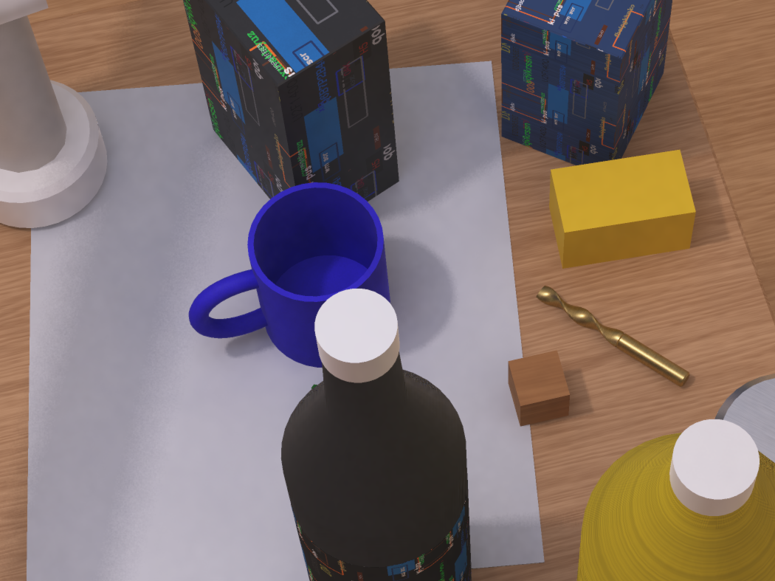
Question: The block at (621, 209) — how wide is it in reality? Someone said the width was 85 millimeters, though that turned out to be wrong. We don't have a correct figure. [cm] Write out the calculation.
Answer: Depth ≈ 108.5 cm
Edges: (552, 219), (692, 197)
Size in pixels = √((692 − 552)² + (219 − 197)²) = 142 px
Focal length ≈ 2090 px
Physical size = depth × size in pixels / focal length = 108.5 × 142 / 2090 = 7.4 cm
